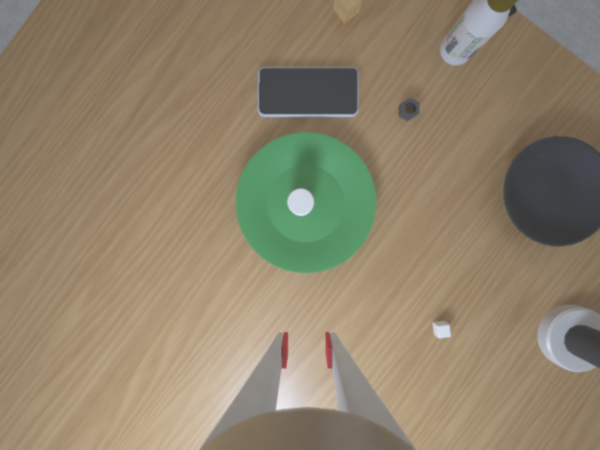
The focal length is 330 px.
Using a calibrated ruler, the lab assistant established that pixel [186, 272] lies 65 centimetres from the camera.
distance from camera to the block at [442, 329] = 62 centimetres
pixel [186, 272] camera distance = 65 centimetres
